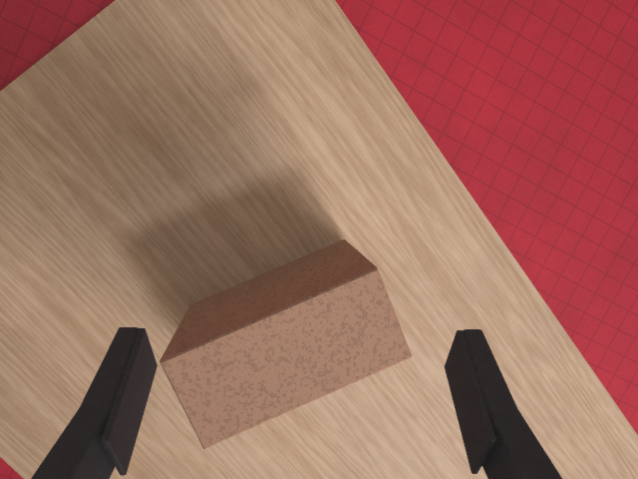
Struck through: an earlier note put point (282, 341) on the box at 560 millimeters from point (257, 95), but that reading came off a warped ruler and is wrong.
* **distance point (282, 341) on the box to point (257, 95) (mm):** 143
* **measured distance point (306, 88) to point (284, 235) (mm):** 86
